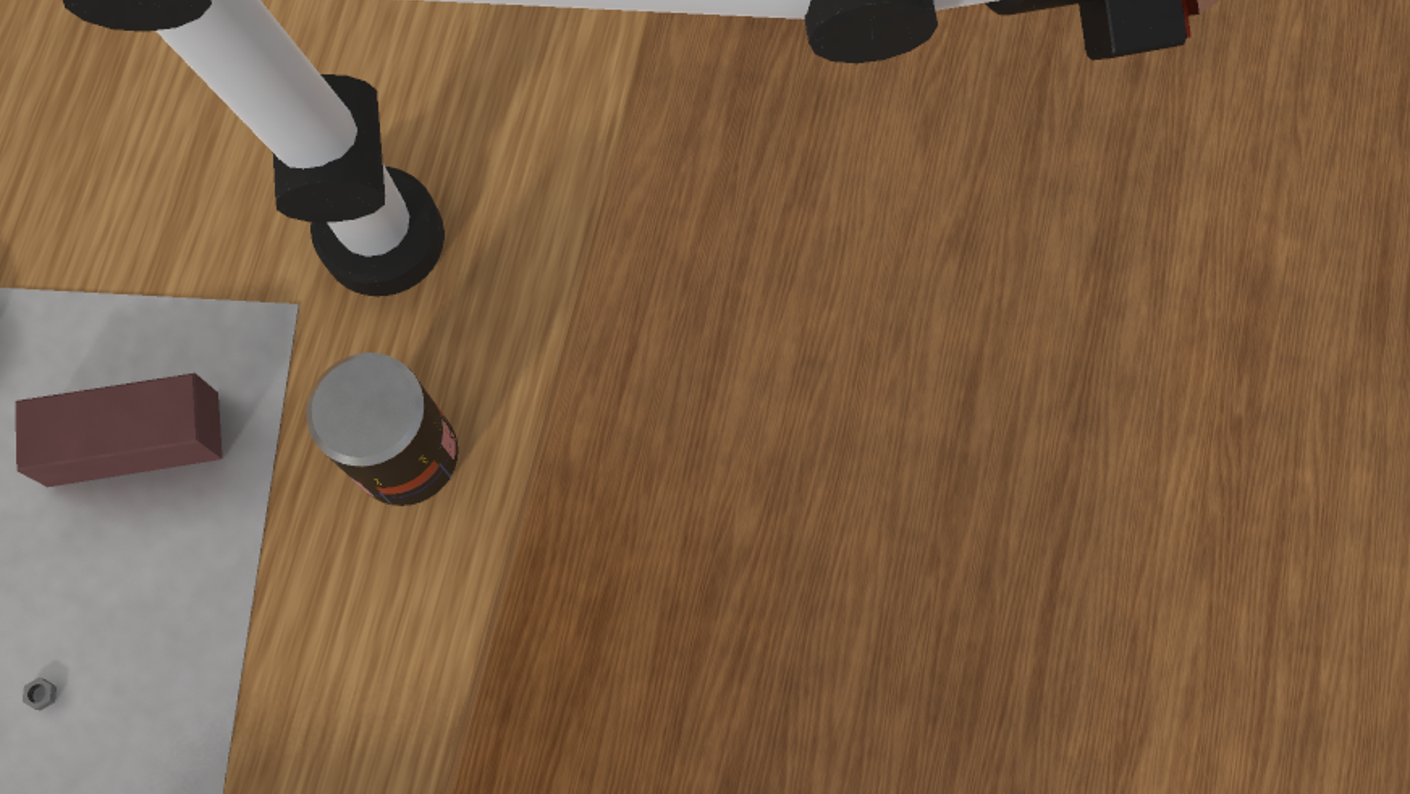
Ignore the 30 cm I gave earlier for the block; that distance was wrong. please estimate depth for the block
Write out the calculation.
Physical span ≈ 5.3 cm
Edge pixels: (110, 387), (123, 474)
Apparent span = √((123 − 110)² + (474 − 387)²) = 88 px
Focal length ≈ 1760 px
Depth = focal length × physical span ÷ apparent span = 1760 × 5.3 ÷ 88 = 106.0 cm
